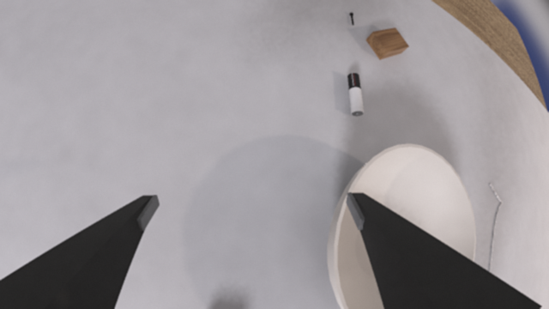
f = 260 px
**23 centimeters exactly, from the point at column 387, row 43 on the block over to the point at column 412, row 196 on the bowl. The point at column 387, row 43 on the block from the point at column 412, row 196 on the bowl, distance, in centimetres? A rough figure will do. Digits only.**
23

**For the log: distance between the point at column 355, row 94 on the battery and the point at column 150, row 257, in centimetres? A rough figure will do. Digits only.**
29

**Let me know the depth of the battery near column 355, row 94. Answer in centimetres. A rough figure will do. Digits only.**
31

